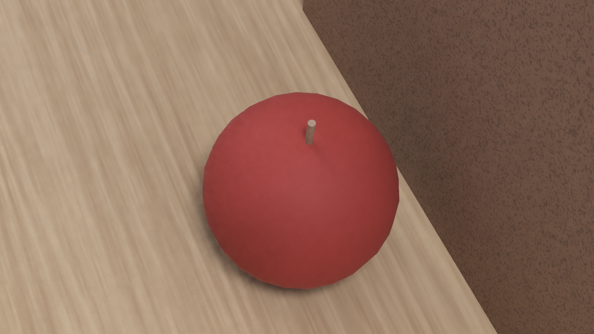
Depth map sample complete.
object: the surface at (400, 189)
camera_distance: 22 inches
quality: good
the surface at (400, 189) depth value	22 inches.
